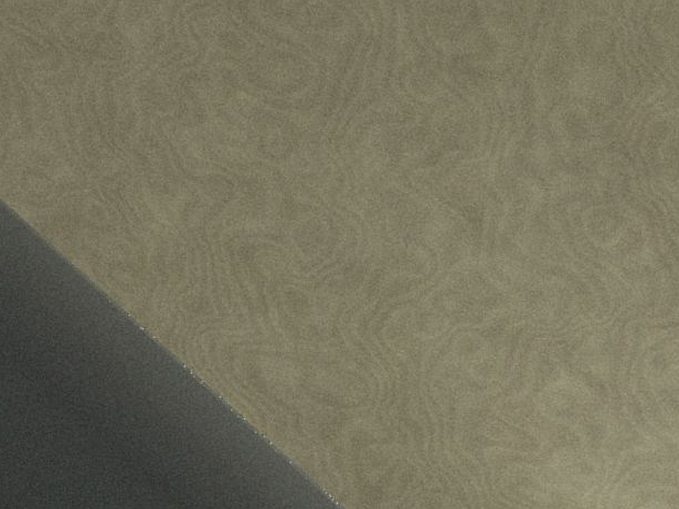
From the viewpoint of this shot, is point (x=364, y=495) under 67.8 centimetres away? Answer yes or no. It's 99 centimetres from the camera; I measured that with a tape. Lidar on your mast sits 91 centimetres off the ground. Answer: no
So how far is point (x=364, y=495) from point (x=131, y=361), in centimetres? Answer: I get 46.3 centimetres.
